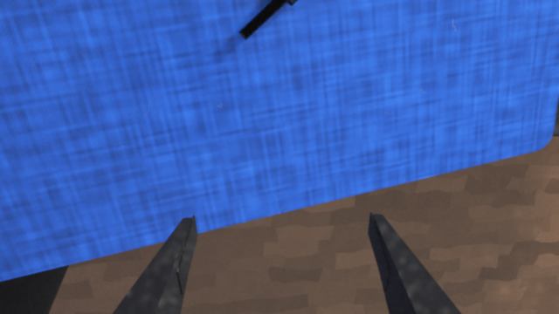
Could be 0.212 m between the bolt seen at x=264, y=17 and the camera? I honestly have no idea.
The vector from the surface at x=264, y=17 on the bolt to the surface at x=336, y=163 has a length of 0.129 m.
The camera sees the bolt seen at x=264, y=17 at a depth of 0.261 m.
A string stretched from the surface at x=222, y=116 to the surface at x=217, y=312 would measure 0.995 m.
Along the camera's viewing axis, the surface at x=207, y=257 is 1.077 m out.
